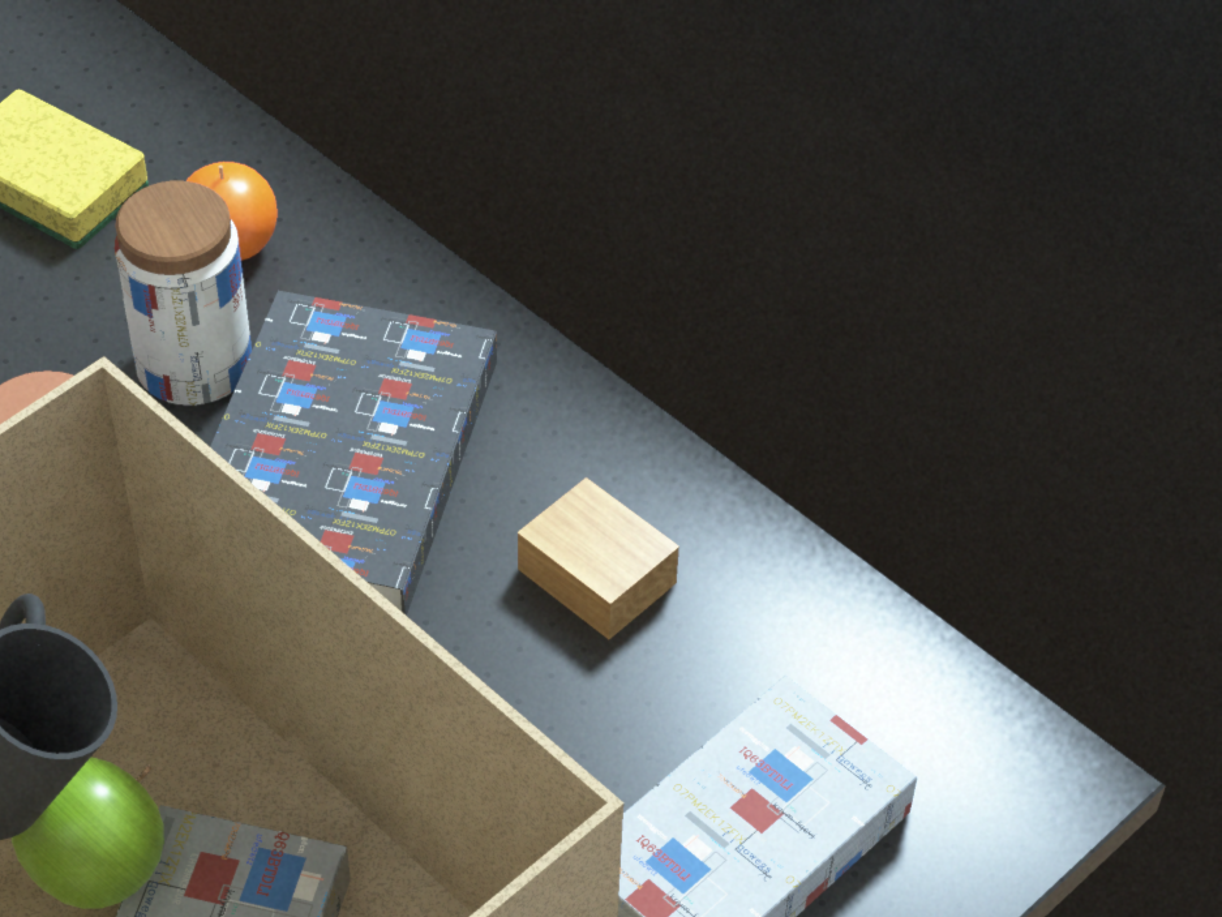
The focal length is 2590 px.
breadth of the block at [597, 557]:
0.08 meters
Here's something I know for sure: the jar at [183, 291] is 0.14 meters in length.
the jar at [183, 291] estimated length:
0.14 meters
